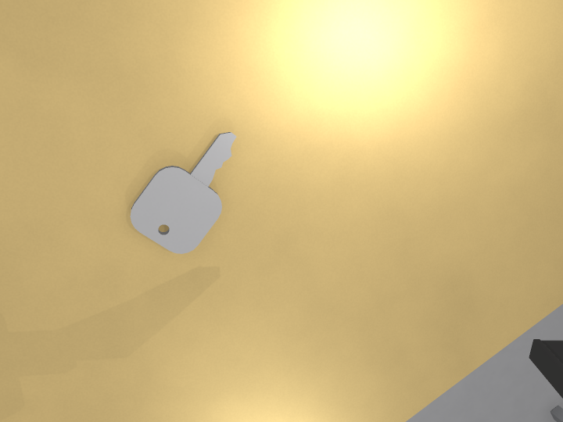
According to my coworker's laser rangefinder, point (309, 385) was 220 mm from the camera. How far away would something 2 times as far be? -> 440 mm
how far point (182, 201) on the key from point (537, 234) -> Approximately 177 mm
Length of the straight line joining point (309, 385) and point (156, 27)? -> Approximately 168 mm
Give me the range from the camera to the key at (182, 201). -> Approximately 179 mm
